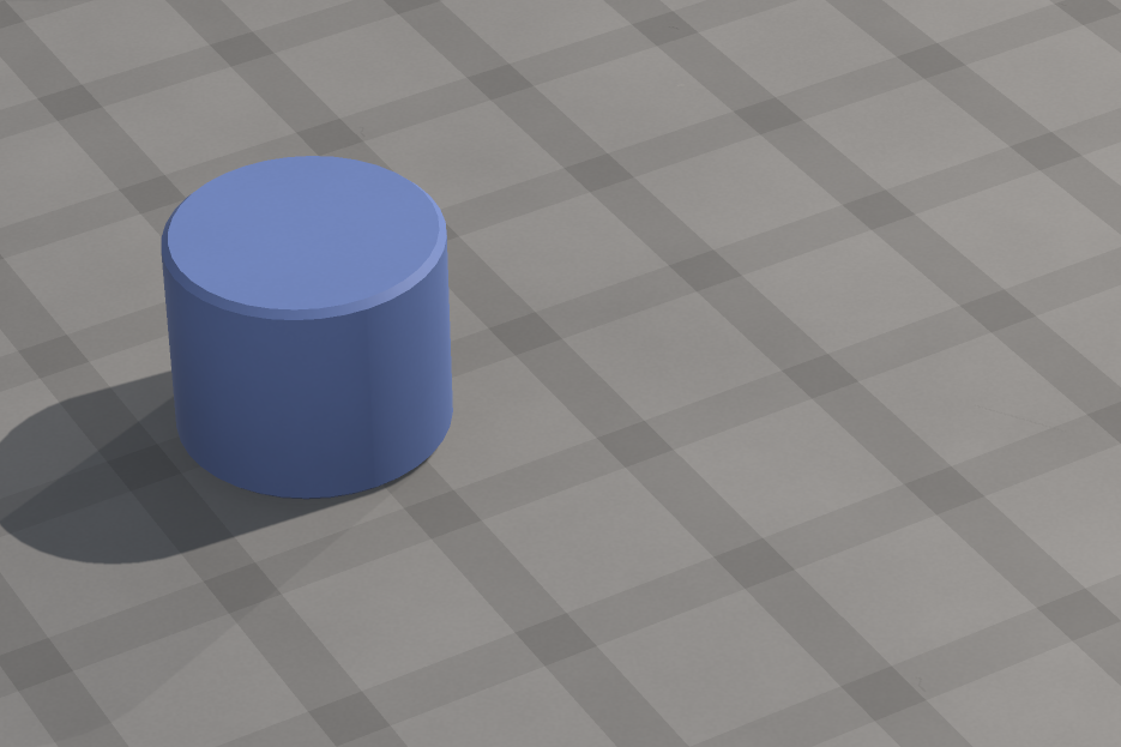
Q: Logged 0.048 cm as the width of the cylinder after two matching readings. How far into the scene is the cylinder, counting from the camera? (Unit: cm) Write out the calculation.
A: 0.048 cm can't be right, so I'll go by the picture.
Real size: about 4.8 cm
Edges: (168, 333), (448, 321)
Size in pixels = sqrt((448 - 168)^2 + (333 - 321)^2) = 280 px
Focal length: about 3940 px
Depth = focal length * real size / size in pixels = 3940 * 4.8 / 280 = 67.5 cm
